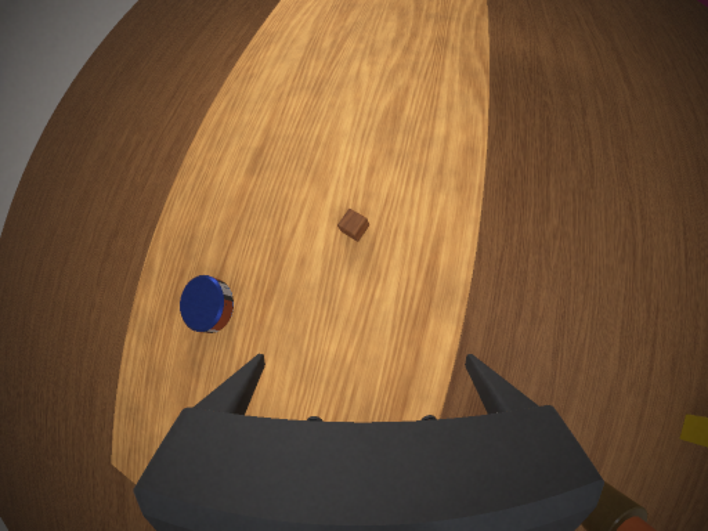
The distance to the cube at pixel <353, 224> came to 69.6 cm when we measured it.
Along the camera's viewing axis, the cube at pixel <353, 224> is 69.6 cm out.
